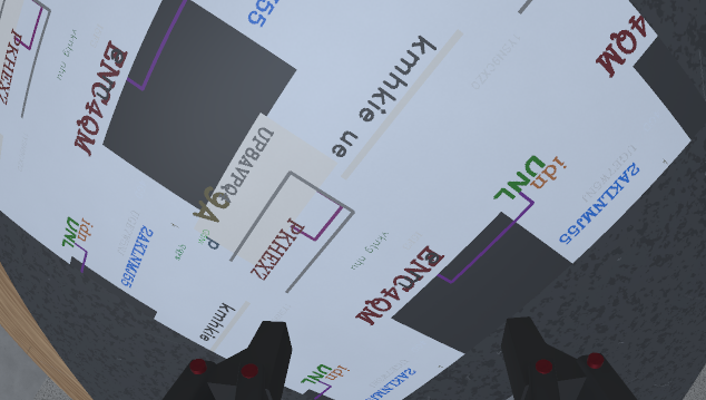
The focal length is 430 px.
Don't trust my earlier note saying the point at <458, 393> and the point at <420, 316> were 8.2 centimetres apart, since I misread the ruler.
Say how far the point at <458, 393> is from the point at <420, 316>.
About 6.1 centimetres.

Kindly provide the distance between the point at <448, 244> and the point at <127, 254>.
About 12.6 centimetres.

